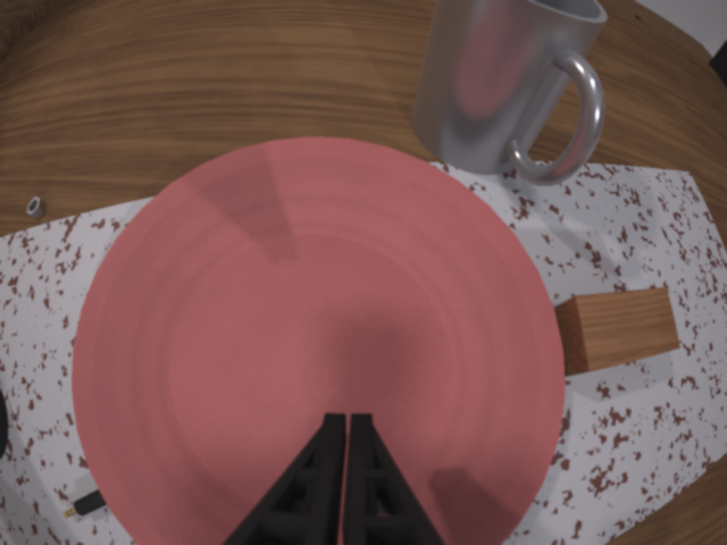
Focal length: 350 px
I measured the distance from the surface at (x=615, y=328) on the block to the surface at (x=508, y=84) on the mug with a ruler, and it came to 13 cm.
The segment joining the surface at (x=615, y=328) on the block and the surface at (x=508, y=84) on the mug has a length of 13 cm.
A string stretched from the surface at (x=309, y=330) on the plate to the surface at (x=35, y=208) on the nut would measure 24 cm.
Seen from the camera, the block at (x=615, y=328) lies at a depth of 14 cm.
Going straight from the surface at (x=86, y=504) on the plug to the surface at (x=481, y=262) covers 25 cm.
